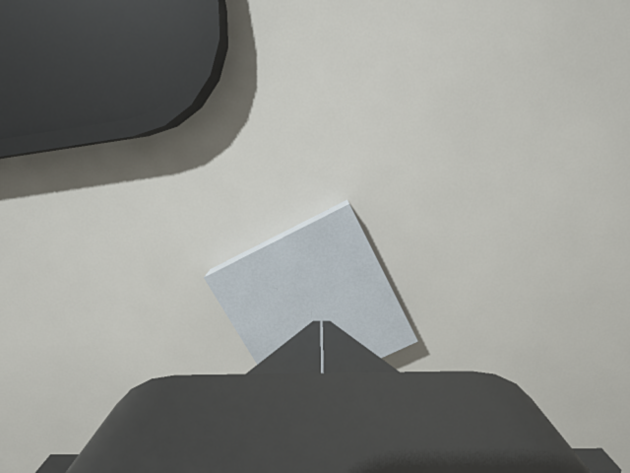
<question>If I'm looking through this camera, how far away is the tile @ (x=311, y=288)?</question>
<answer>5.7 inches.</answer>
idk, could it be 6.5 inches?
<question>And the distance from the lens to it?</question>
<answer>5.7 inches.</answer>
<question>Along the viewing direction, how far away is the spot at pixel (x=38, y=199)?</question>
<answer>5.8 inches.</answer>
